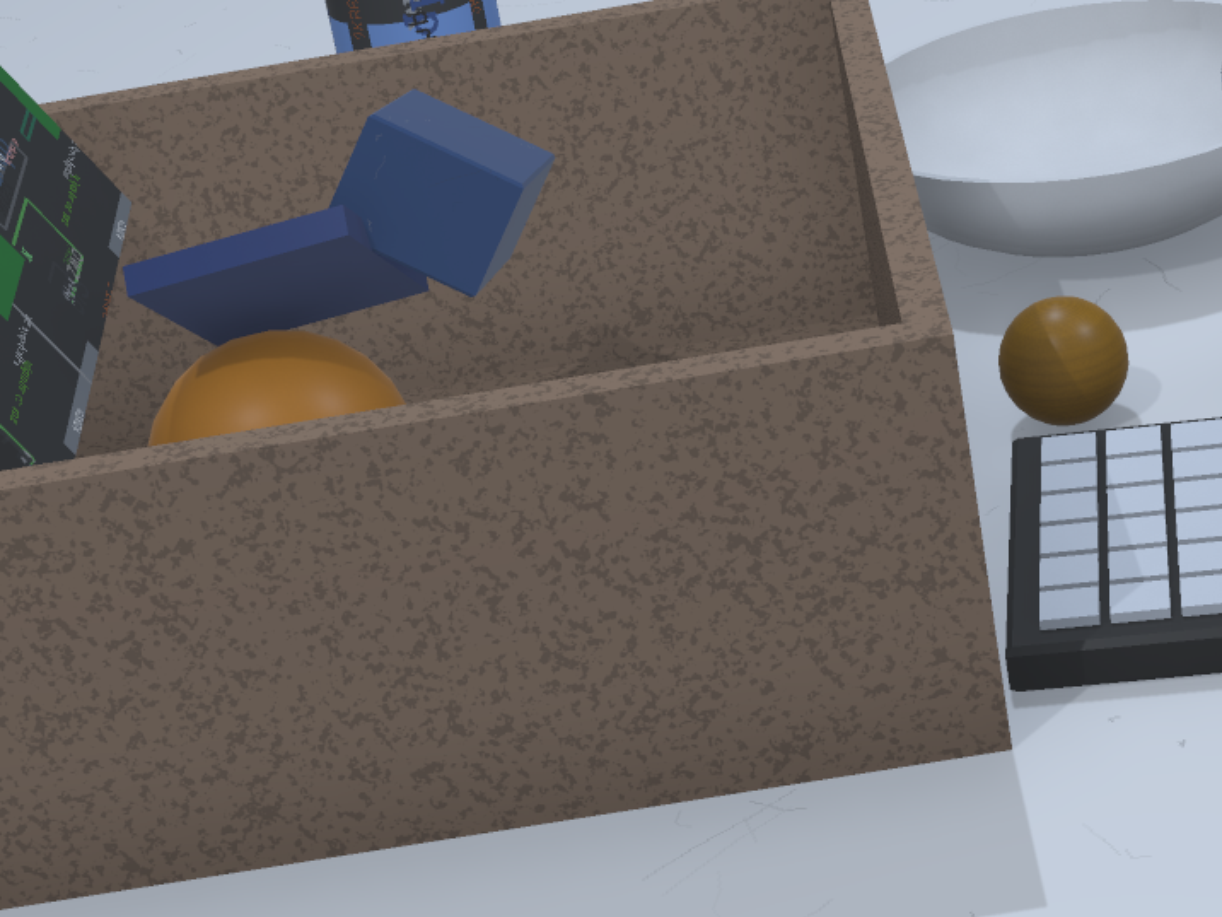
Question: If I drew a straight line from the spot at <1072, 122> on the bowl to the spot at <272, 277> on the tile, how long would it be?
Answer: 390 mm

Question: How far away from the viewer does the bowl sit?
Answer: 1263 mm

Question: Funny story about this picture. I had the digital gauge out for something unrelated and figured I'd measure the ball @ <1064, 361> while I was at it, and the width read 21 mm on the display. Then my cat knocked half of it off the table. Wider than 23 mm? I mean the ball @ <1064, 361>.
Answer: no

